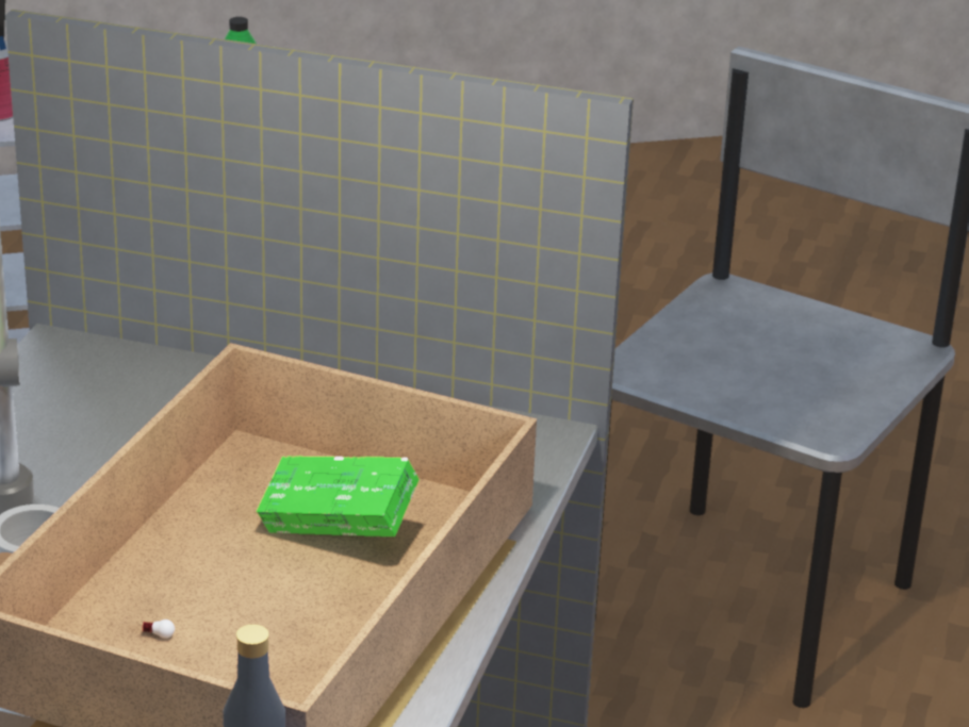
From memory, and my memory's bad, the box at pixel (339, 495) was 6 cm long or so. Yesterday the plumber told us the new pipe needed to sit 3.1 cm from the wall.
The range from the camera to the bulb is 267 cm.
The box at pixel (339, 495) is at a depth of 279 cm.
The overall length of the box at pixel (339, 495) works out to 18 cm.
